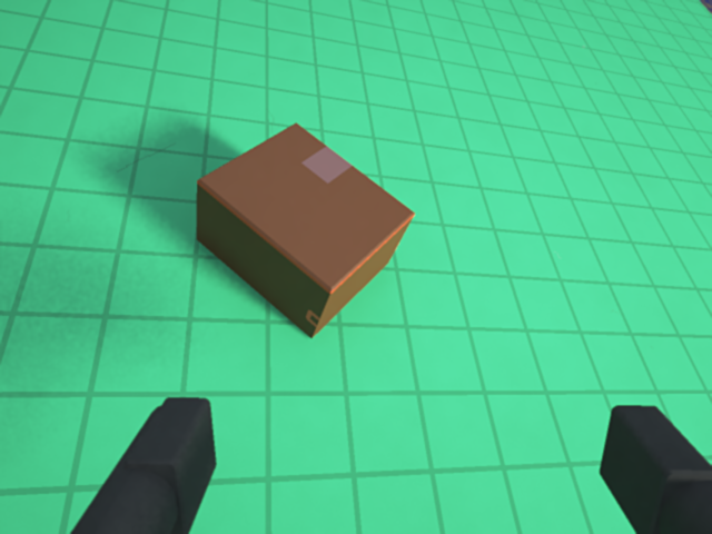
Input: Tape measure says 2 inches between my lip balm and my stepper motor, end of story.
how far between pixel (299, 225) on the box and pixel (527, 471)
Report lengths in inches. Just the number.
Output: 5
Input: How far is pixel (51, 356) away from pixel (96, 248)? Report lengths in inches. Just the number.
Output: 2
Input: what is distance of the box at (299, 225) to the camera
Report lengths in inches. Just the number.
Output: 7
